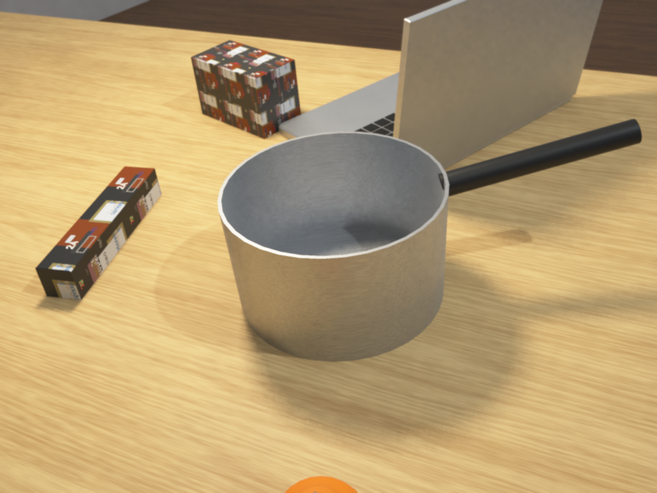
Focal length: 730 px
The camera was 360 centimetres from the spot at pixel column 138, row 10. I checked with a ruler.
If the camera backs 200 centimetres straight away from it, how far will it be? 560 centimetres.
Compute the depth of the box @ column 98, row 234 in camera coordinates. Approx. 73.8 centimetres.
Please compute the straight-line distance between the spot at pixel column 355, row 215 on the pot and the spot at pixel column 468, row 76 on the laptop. Approx. 19.4 centimetres.
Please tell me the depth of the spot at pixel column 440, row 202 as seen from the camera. Approx. 65.3 centimetres.
